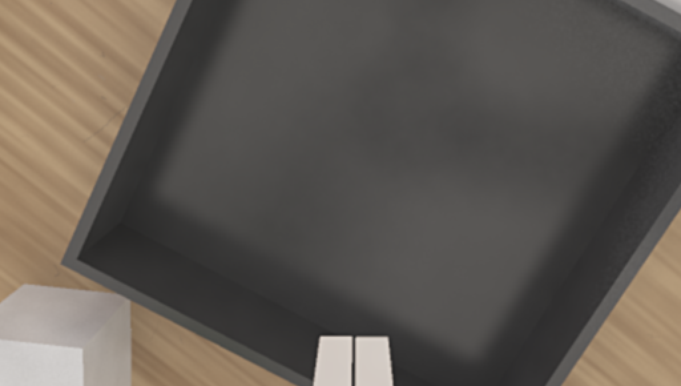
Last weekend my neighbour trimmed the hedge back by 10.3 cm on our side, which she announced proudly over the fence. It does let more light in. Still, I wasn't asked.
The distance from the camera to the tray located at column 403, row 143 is 26.8 cm.
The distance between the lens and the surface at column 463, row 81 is 26 cm.
